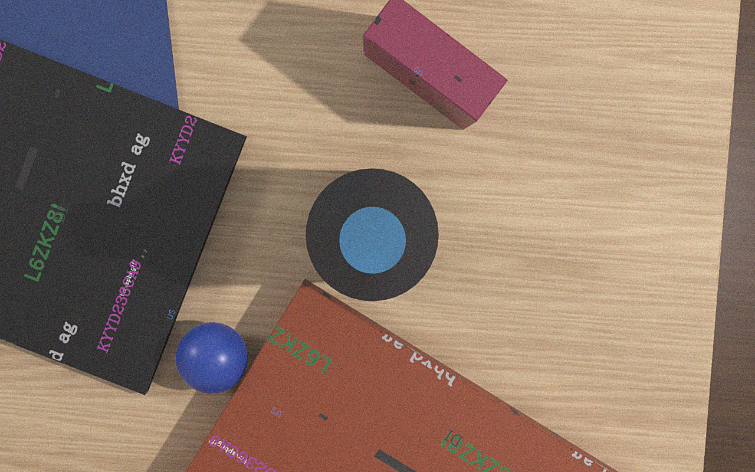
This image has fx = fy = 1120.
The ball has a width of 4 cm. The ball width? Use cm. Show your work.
Real size ≈ 4.0 cm (as stated)
Answer: 4.0 cm
